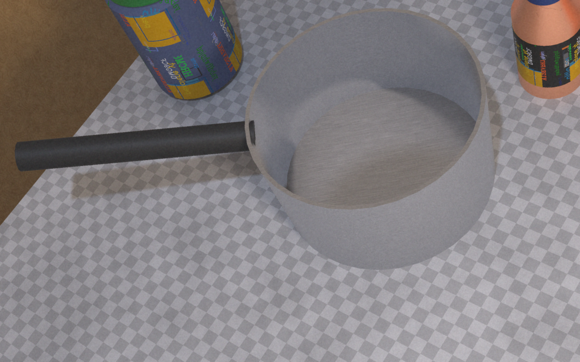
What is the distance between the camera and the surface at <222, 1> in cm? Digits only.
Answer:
89
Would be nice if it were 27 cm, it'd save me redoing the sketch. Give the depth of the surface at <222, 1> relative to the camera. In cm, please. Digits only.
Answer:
89
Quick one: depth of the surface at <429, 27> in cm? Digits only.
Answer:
69.7
